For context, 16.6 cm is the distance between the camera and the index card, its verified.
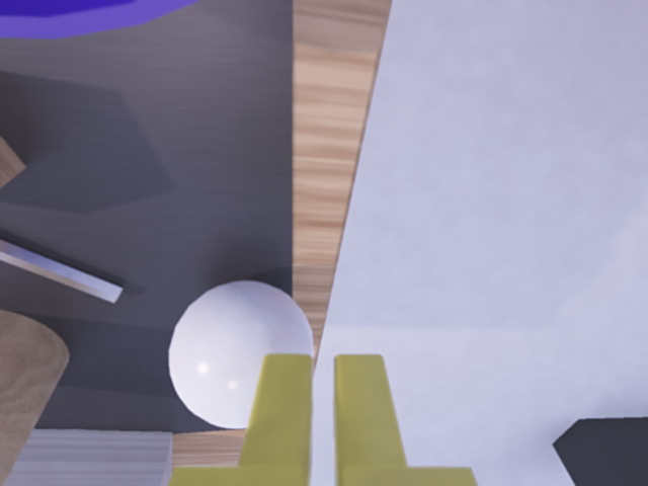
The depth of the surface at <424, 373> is 135.2 cm.
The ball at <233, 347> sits 11.8 cm from the camera.
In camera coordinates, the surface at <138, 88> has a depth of 10.8 cm.
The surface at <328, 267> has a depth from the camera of 15.9 cm.
